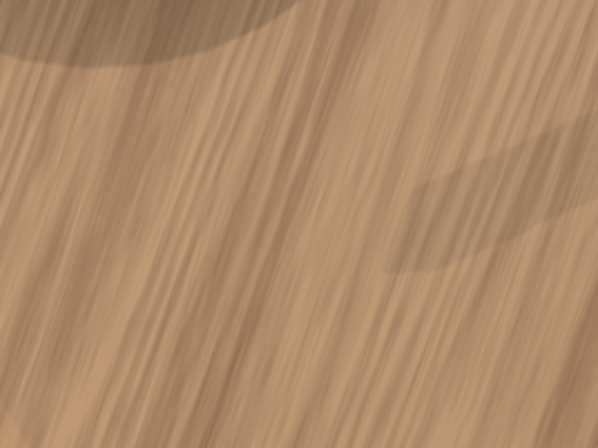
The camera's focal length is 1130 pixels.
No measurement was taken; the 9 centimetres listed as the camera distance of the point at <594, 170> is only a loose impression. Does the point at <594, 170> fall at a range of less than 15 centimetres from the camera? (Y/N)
N
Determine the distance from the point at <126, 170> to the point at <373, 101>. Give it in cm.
approximately 4.6 centimetres
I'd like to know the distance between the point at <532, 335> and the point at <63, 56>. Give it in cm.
approximately 9.9 centimetres
